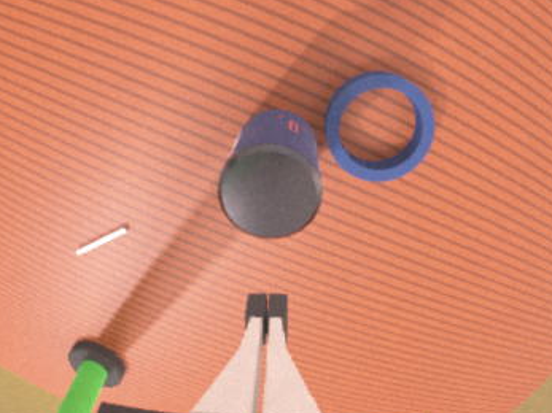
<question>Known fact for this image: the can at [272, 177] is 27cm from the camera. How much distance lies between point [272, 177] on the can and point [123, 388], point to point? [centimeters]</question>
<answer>50.6cm</answer>
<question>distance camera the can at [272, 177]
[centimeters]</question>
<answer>27cm</answer>
